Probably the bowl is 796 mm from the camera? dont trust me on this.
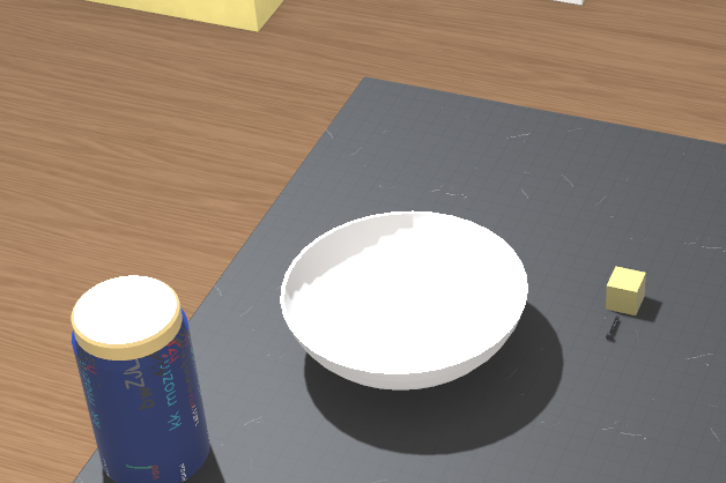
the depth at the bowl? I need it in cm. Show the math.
Real size ≈ 18.4 cm
Endpoints: (280, 301), (525, 301)
Apparent size = 525 - 280 = 245 px
Focal length ≈ 1770 px
Depth = focal length · real size / apparent size = 1770 · 18.4 / 245 = 132.9 cm
